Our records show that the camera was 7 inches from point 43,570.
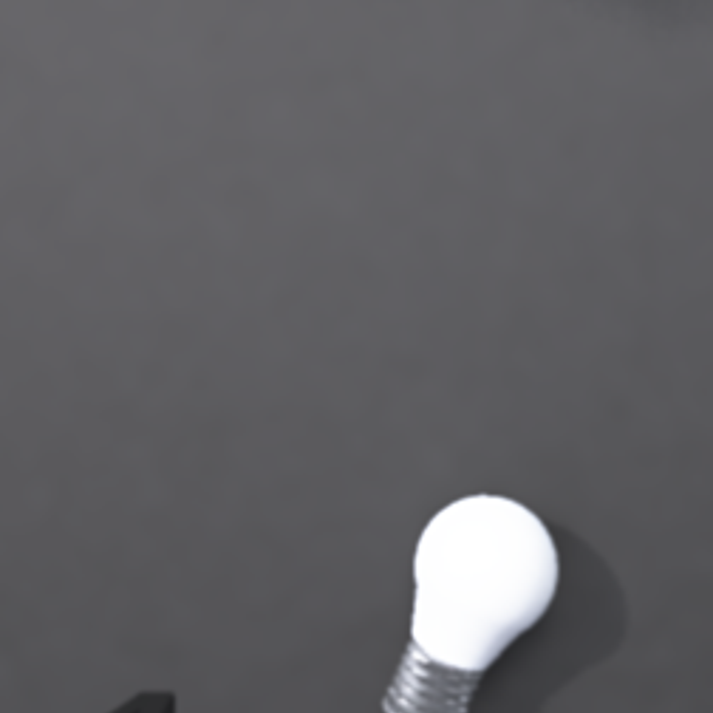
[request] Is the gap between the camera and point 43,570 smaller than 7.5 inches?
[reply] Yes
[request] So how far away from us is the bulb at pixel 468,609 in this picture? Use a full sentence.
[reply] The bulb at pixel 468,609 is at a depth of 5.3 inches.
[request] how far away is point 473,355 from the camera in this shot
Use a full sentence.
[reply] The camera sees point 473,355 at a depth of 6.3 inches.
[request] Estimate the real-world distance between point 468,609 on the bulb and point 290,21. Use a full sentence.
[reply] A string stretched from point 468,609 on the bulb to point 290,21 would measure 4.5 inches.
